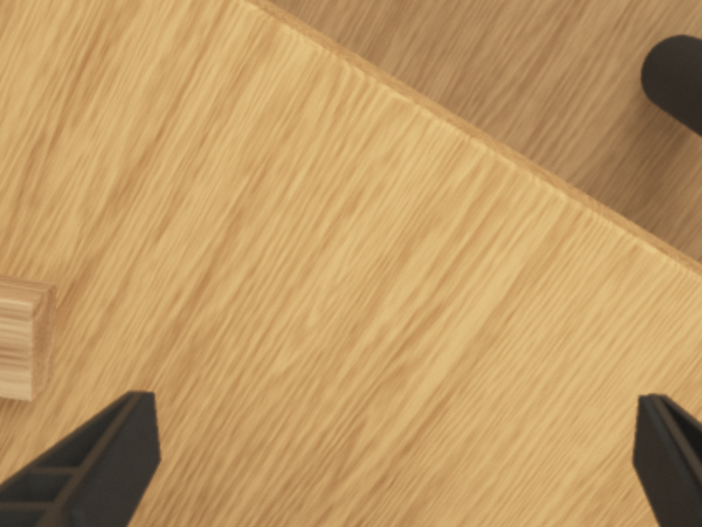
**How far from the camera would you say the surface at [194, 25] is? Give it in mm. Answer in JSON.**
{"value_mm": 275}

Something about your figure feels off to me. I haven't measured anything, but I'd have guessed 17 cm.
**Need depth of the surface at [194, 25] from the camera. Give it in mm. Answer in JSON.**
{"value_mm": 275}

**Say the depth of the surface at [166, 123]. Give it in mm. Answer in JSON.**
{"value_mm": 288}

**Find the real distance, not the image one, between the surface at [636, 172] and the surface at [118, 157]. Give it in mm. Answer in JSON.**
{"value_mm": 799}

